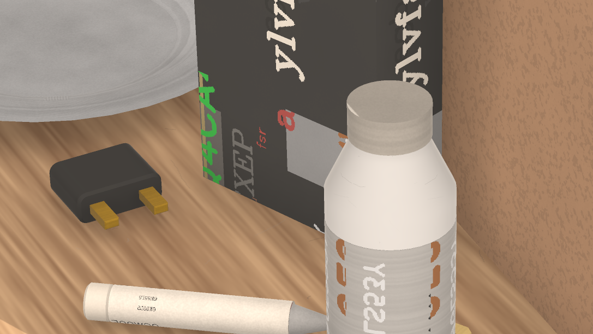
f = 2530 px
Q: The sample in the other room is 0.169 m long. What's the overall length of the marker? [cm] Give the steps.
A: Distance from the camera ≈ 96.0 cm
Endpoints: (83, 300), (326, 323)
Span in the image = √((326 − 83)² + (323 − 300)²) = 244 px
True span = distance from the camera × span in the image ÷ focal length = 96.0 × 244 ÷ 2530 = 9.3 cm
